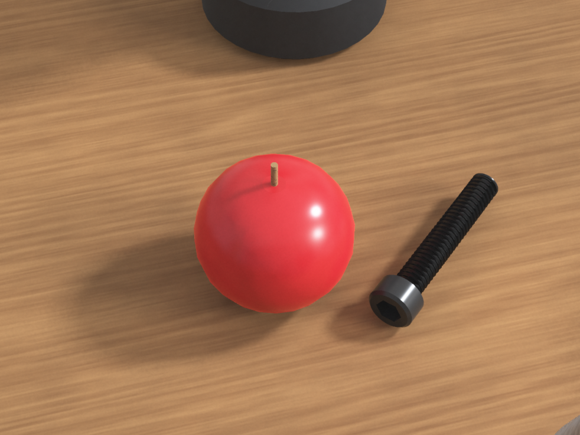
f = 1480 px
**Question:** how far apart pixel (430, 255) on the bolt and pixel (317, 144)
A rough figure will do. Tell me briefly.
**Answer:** Around 8 centimetres.

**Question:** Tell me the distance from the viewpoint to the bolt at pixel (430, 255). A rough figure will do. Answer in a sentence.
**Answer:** The camera is 56 centimetres from the bolt at pixel (430, 255).

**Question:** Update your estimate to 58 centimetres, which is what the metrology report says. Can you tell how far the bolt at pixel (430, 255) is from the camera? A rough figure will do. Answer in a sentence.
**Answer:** It's 58 centimetres away.

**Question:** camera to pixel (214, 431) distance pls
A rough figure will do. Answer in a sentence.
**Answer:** That's 54 centimetres.

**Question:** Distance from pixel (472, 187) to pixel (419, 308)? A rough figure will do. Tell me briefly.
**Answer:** Straight line: 6 centimetres.

